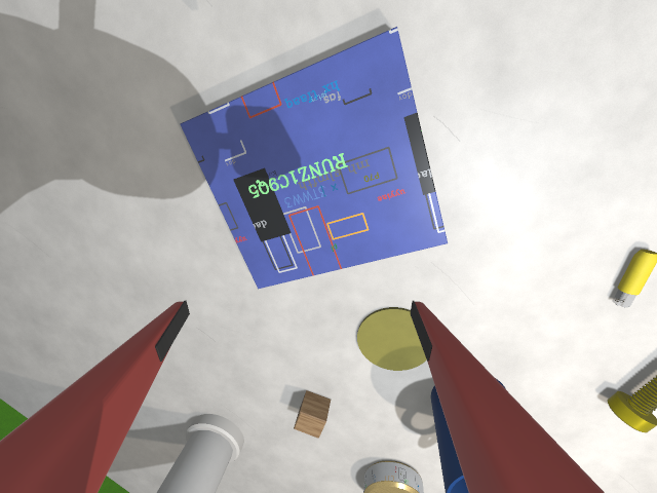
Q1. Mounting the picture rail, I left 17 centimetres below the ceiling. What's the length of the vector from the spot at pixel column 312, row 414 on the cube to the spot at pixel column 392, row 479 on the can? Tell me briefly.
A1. approx 15.4 centimetres

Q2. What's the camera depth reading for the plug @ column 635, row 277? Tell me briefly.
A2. 28.1 centimetres.

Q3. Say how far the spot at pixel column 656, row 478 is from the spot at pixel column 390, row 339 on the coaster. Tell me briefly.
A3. Just about 37.6 centimetres.

